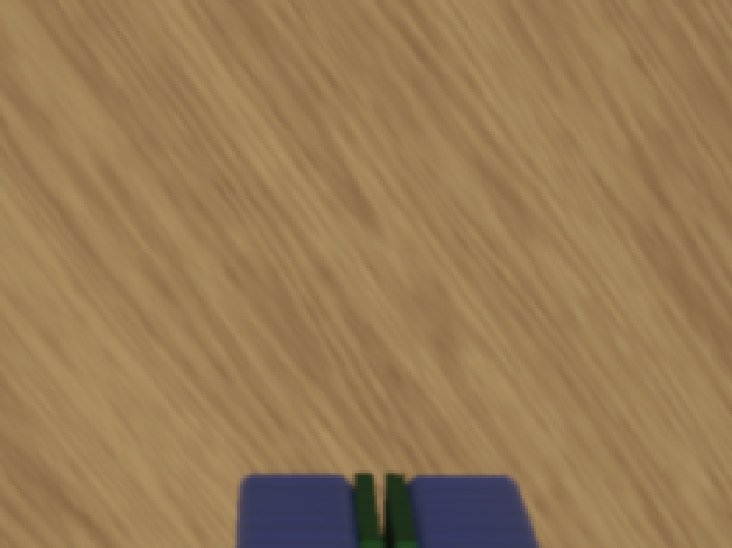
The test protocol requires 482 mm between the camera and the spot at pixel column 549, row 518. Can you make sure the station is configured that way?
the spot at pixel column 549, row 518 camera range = 478 mm
